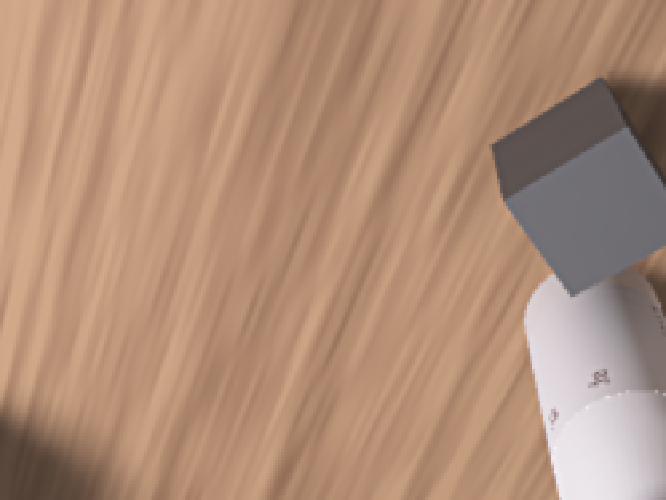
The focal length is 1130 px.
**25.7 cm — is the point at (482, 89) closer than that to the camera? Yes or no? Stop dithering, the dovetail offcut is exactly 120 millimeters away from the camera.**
No.

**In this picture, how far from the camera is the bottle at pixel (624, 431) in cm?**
Looks like 29.3 cm.

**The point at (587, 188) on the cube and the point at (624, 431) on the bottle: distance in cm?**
About 6.8 cm, straight-line.

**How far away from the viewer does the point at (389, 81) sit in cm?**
Roughly 34 cm.

